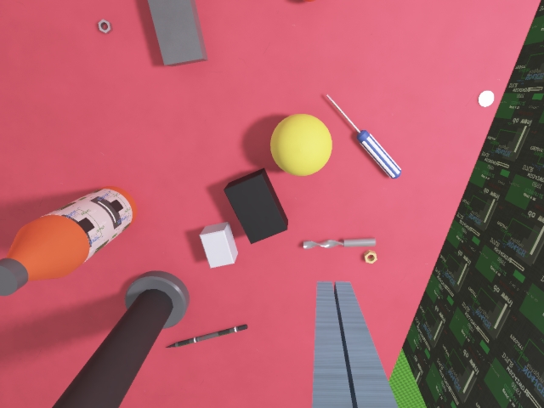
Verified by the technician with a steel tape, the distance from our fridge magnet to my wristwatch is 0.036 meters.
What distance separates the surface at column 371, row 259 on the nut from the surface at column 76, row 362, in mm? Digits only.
502

